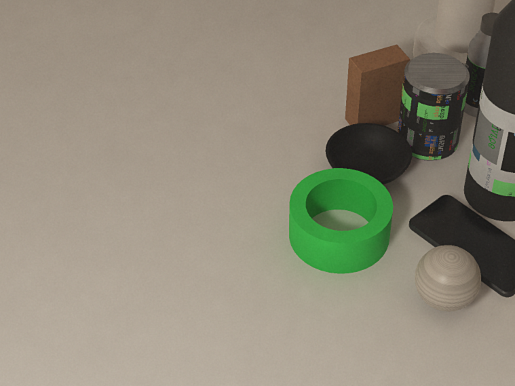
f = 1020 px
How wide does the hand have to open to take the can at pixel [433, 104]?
Approx. 0.071 metres
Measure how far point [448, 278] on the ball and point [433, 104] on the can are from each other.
Approx. 0.227 metres
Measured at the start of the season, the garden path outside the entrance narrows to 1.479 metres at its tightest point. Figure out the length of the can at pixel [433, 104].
Approx. 0.126 metres
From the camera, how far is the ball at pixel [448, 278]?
Approx. 0.998 metres
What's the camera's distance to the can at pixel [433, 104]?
Approx. 1.142 metres
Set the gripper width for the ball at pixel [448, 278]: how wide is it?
Approx. 0.064 metres
